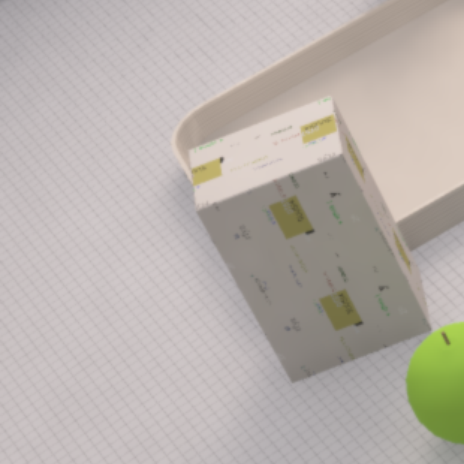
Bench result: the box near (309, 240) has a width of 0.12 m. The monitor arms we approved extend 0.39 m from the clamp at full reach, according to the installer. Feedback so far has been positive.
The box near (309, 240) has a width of 0.12 m.
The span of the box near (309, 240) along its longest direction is 0.19 m.
